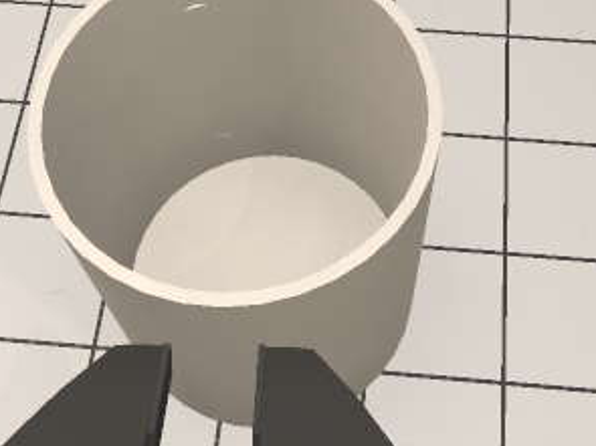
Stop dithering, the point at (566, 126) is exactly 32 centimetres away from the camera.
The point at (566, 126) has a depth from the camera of 32 centimetres.
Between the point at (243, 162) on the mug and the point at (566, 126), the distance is 10 centimetres.
